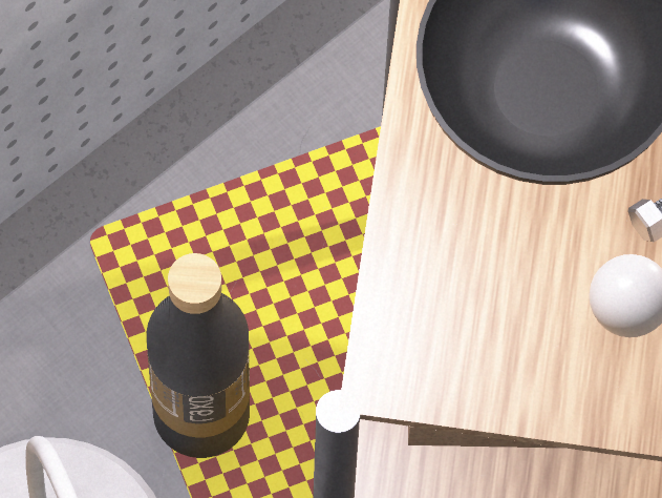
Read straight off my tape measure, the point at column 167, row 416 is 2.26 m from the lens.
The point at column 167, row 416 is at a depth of 2.26 m.
